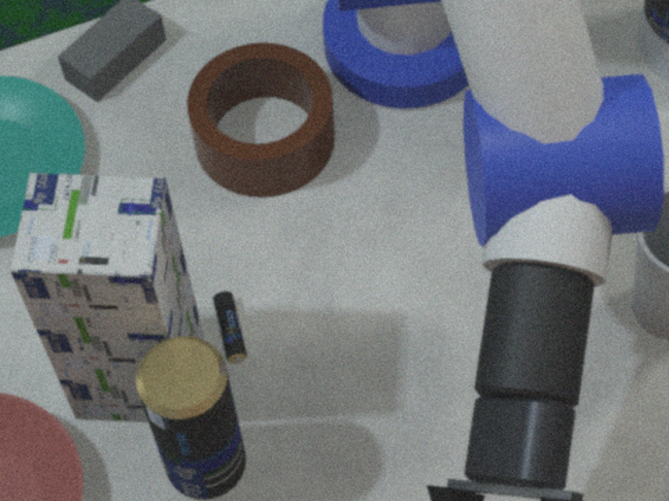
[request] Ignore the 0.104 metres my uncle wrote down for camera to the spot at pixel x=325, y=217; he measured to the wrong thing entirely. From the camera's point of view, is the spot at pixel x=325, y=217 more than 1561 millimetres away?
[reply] no
